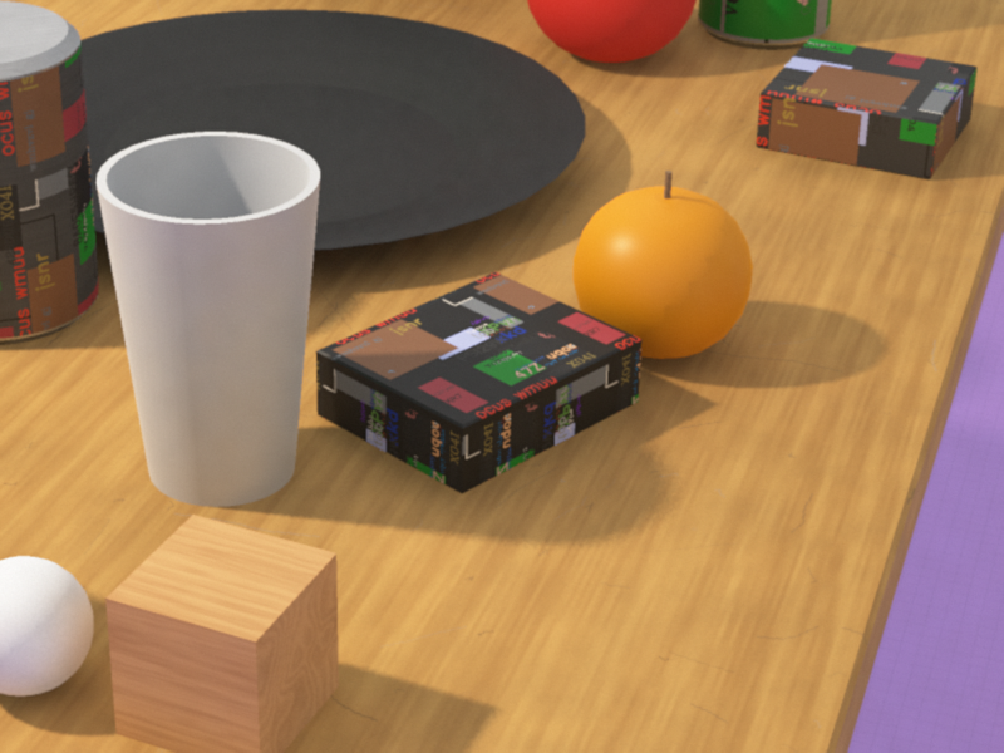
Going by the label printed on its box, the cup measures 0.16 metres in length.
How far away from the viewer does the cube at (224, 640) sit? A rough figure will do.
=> 0.79 metres.
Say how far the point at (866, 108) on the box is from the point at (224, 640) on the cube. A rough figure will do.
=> I get 0.63 metres.
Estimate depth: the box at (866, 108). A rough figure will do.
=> It's 1.29 metres away.
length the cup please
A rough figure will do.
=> 0.16 metres, as you mentioned.
